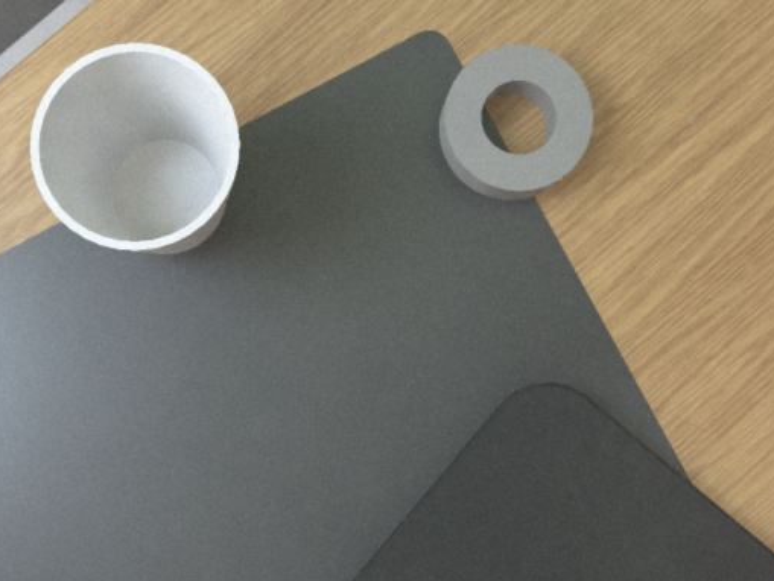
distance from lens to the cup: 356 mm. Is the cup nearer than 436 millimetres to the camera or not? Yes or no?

Yes

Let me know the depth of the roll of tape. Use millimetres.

About 346 millimetres

